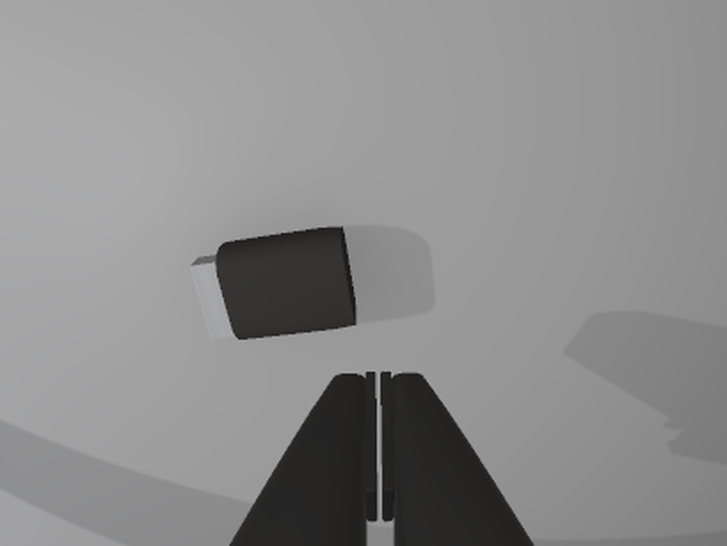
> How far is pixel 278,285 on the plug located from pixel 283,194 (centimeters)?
2.7 centimeters
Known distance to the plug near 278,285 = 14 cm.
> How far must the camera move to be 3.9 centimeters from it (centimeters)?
10.1 centimeters
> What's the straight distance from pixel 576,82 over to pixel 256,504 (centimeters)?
14.4 centimeters
